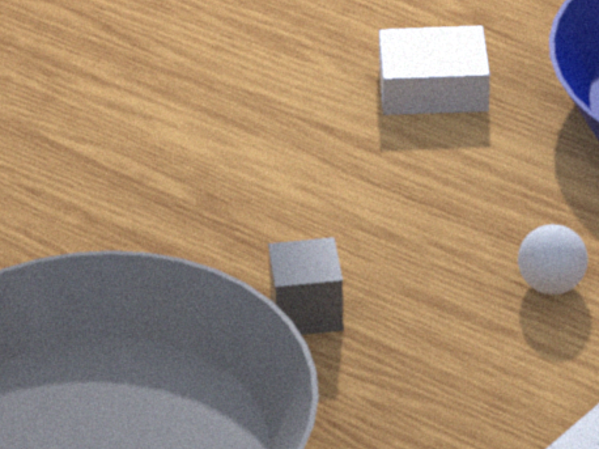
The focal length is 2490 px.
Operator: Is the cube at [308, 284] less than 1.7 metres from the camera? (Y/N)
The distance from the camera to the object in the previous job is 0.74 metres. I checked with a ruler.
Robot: Y
